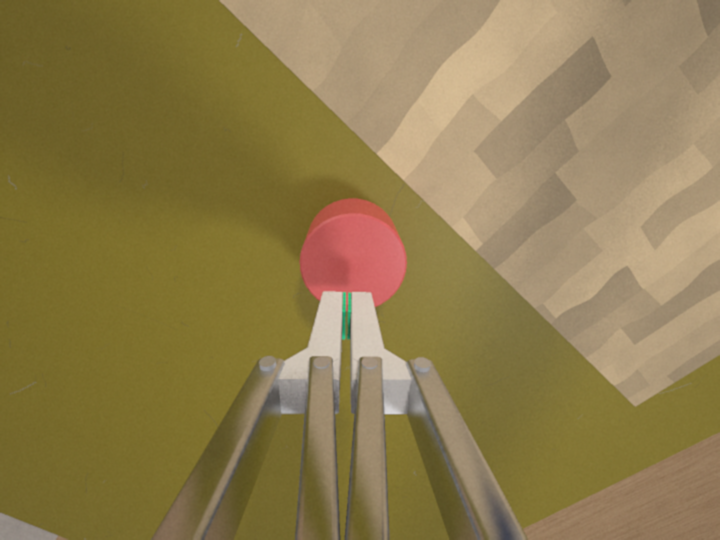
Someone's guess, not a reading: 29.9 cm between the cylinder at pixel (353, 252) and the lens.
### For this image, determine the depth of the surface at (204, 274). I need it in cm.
around 18.7 cm

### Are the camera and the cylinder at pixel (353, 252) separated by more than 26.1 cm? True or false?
false

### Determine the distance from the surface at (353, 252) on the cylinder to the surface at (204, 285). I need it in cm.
around 9.9 cm

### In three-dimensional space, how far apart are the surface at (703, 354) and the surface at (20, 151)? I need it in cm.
around 42.6 cm

